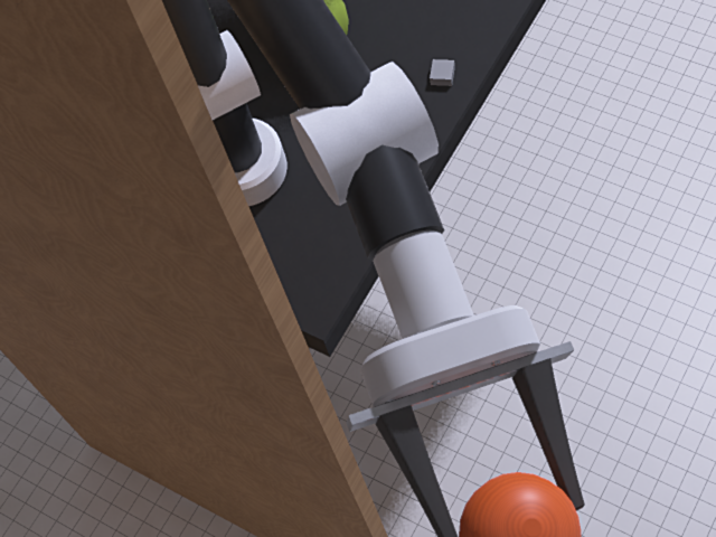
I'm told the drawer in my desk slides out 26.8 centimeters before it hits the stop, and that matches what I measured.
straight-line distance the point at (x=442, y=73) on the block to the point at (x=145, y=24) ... 56.2 centimeters
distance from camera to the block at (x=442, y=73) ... 115.9 centimeters
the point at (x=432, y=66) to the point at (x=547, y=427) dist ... 56.5 centimeters
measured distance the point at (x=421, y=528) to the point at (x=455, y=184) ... 57.5 centimeters
